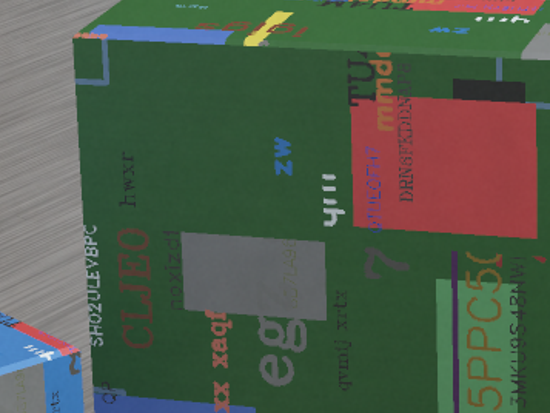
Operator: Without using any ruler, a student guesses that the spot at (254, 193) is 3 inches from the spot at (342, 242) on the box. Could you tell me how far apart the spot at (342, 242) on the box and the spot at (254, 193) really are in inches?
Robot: 0.6
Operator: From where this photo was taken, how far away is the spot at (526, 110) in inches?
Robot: 15.8
